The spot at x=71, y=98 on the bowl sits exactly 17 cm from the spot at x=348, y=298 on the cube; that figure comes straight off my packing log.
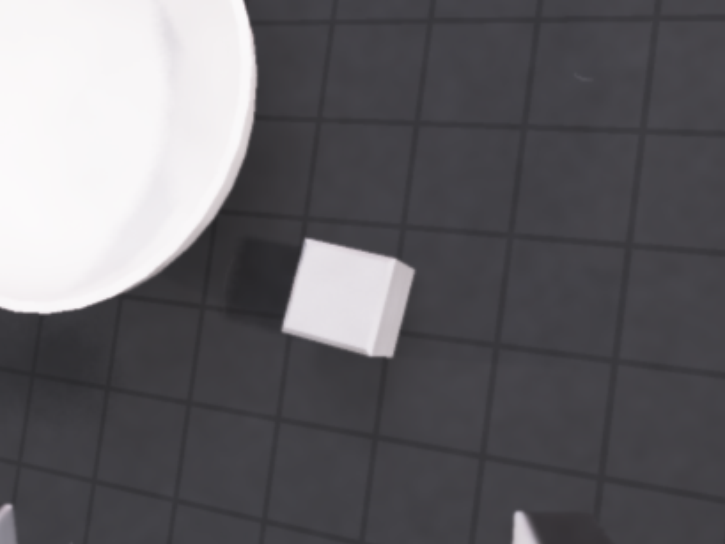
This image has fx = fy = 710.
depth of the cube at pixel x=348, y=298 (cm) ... 24
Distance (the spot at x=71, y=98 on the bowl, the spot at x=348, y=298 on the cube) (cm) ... 17
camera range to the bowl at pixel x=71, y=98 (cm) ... 32
